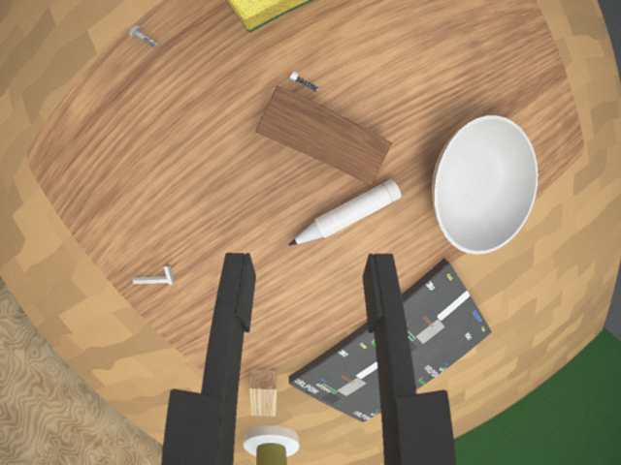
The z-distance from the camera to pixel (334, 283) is 28.1 cm.
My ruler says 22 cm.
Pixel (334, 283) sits 22 cm from the camera.
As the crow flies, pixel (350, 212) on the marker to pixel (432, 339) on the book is 15.8 cm.
